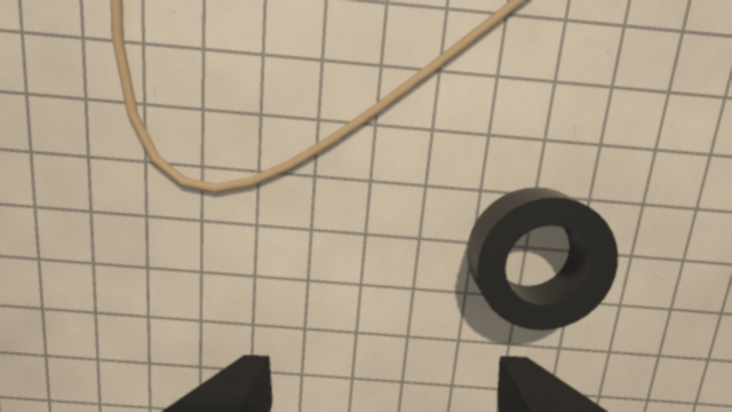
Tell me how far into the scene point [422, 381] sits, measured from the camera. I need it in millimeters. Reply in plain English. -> The scene depth at point [422, 381] is 218 millimeters.
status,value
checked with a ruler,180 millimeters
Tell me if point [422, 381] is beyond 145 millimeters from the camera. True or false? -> true
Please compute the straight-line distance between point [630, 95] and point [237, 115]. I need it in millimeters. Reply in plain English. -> In the real scene, point [630, 95] and point [237, 115] are separated by 127 millimeters, point to point.
